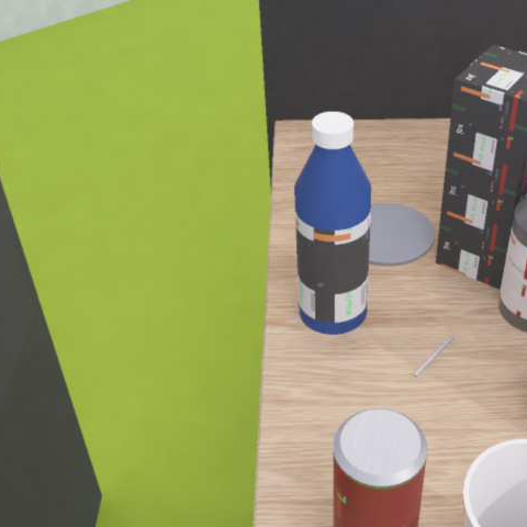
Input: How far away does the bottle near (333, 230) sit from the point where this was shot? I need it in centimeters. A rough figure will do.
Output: 64
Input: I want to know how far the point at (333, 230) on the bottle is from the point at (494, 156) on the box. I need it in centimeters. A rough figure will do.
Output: 15
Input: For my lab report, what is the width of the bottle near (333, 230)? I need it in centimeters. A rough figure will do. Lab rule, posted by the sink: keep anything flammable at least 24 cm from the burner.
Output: 6
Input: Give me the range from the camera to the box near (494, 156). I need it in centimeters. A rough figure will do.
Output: 68
